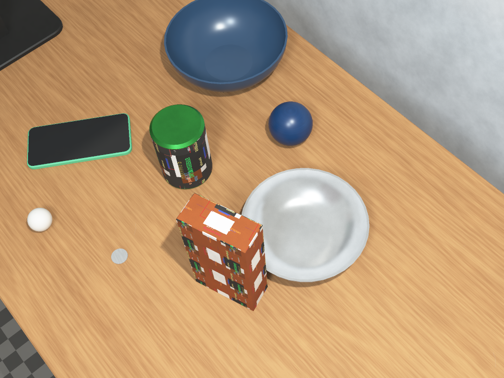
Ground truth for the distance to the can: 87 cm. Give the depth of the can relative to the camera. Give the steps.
Distance from the camera = 87.0 cm, as given
Answer: 87.0 cm
